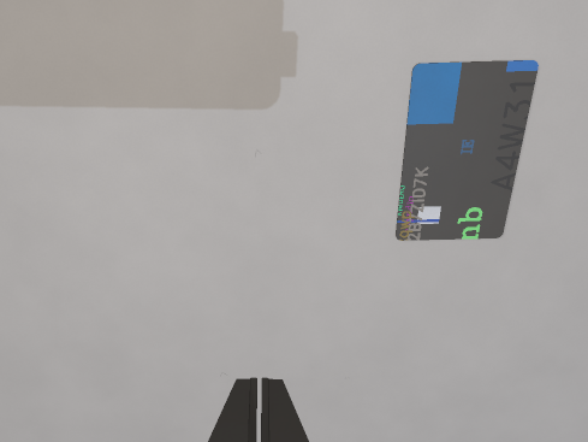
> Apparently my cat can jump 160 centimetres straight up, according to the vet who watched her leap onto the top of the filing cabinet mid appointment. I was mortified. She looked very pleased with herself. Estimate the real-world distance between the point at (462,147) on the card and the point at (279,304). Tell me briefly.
I'd say 12.2 centimetres.
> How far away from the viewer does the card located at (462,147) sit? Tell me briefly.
It's 23 centimetres away.
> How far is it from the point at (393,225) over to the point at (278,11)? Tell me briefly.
It comes to 11.5 centimetres.
